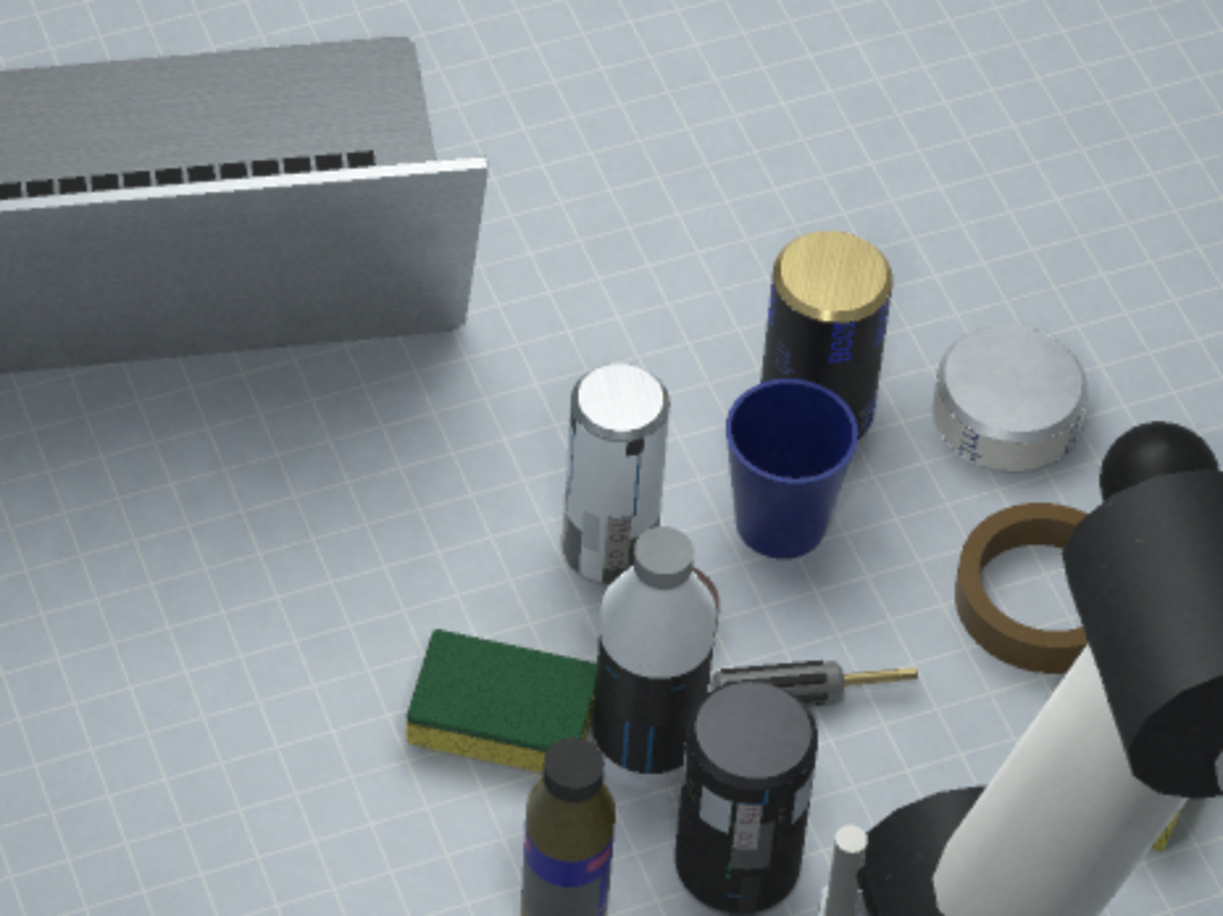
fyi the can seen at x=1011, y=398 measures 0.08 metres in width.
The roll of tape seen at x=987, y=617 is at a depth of 2.34 metres.
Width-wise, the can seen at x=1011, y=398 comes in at 0.08 metres.
